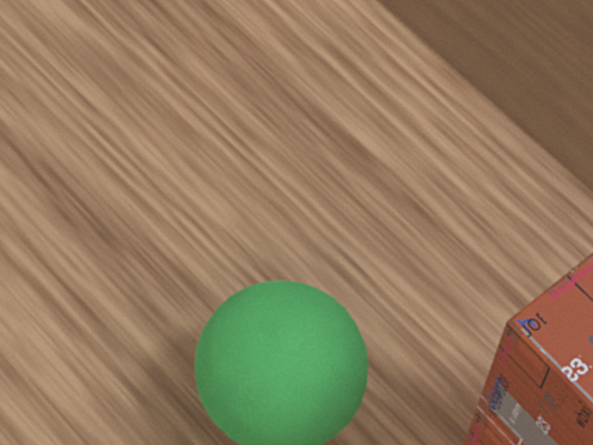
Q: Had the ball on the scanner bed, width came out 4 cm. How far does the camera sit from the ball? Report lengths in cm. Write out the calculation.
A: Physical size ~ 4.0 cm (given)
Edges: (220, 305), (342, 427)
Apparent size = sqrt((342 - 220)**2 + (427 - 305)**2) = 173 px
Focal length ~ 1690 px
Depth = focal length * physical size / apparent size = 1690 * 4.0 / 173 = 39.1 cm
